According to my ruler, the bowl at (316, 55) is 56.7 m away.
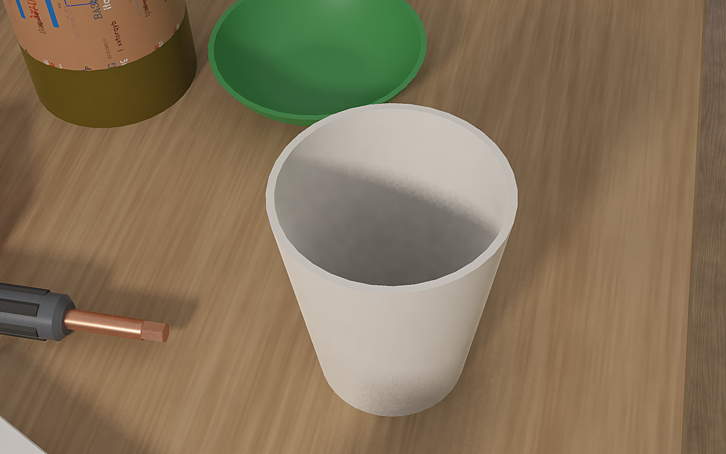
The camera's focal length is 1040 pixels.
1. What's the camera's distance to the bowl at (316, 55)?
Roughly 56.7 cm. The 56.7 m figure must have the wrong number or unit.
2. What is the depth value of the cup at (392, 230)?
43.8 cm from the camera.
